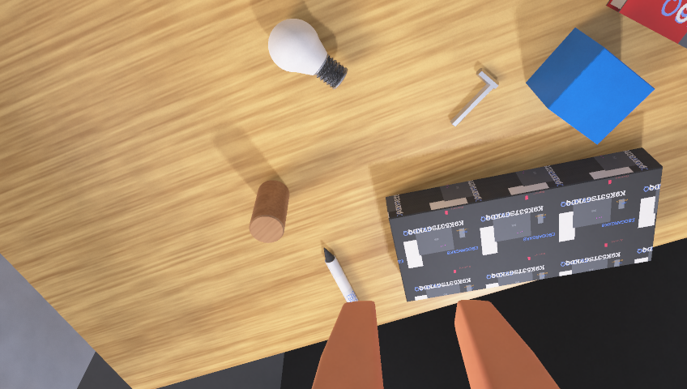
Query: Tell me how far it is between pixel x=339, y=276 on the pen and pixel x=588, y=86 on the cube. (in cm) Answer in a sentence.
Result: A straight line from pixel x=339, y=276 on the pen to pixel x=588, y=86 on the cube would be 24 cm long.
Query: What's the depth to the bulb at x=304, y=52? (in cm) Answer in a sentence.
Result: The bulb at x=304, y=52 sits 31.5 cm from the camera.
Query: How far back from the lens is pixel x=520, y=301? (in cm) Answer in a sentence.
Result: Along the camera's viewing axis, pixel x=520, y=301 is 84.9 cm out.
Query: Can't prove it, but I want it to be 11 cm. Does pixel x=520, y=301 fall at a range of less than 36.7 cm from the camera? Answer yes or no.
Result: No.
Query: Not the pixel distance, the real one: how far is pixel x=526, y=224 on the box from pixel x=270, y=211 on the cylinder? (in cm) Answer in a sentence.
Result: Taking depth into account, pixel x=526, y=224 on the box and pixel x=270, y=211 on the cylinder are 19.1 cm apart.
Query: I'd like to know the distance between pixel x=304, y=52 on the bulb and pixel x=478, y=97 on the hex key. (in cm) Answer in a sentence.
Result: The vector from pixel x=304, y=52 on the bulb to pixel x=478, y=97 on the hex key has a length of 12.7 cm.
